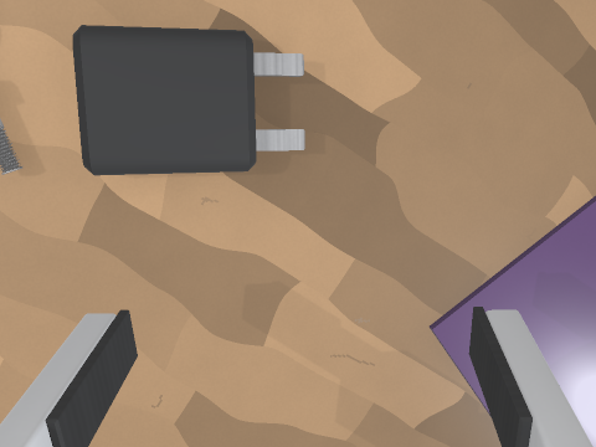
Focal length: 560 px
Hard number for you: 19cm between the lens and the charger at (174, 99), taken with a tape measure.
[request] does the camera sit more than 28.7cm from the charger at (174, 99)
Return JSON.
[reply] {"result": false}
